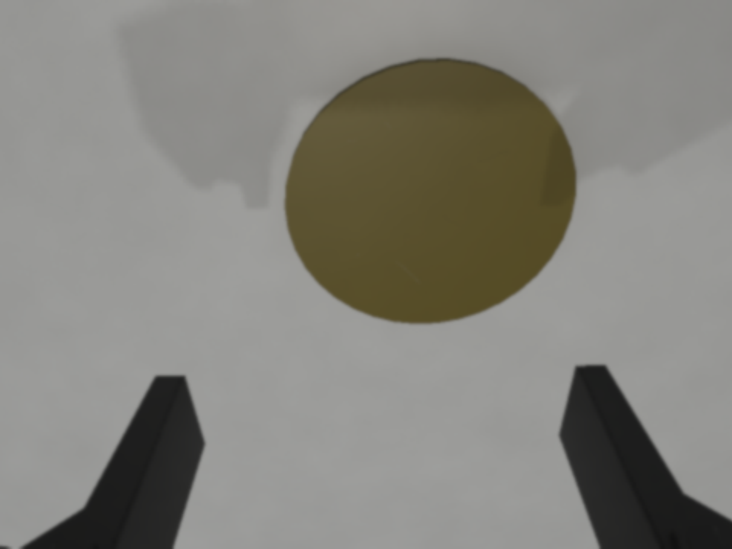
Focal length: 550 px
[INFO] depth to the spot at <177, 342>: 9 inches
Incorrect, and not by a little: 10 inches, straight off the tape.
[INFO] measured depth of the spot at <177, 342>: 10 inches
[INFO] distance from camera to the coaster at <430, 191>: 8 inches
